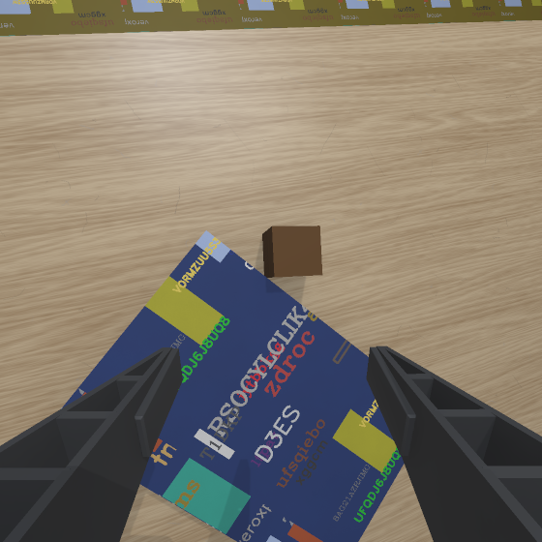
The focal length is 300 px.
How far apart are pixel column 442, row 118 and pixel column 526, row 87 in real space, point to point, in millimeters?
Approximately 117 mm
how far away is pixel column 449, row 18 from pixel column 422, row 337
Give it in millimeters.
Approximately 1452 mm
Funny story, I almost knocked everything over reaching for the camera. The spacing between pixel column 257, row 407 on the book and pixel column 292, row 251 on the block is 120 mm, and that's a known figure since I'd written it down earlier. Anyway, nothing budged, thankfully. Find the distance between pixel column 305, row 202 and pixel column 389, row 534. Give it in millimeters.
Approximately 304 mm
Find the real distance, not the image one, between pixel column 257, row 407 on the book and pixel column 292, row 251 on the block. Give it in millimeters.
120 mm
